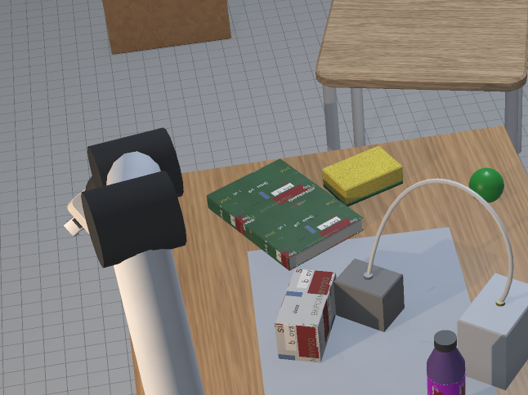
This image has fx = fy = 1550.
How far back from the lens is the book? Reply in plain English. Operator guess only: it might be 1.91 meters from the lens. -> I'd say 2.45 meters.
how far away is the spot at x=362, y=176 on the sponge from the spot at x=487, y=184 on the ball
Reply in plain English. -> Just about 0.2 meters.
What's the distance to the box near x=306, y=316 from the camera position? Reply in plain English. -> It's 2.2 meters away.
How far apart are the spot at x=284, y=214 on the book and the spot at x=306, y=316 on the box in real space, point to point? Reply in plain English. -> 0.3 meters
